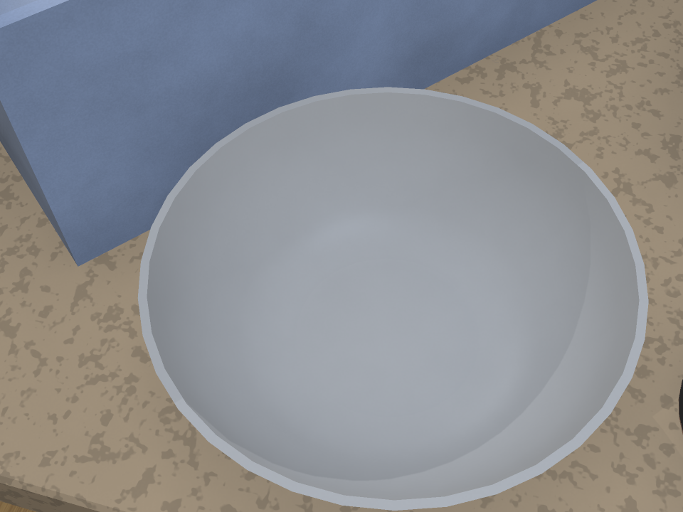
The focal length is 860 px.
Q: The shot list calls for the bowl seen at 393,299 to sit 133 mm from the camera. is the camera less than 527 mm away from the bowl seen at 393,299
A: yes
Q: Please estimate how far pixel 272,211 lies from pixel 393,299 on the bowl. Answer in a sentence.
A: That's roughly 60 mm.
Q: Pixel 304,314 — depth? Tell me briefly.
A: Somewhere near 338 mm.
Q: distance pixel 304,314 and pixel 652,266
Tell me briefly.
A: About 144 mm, straight-line.
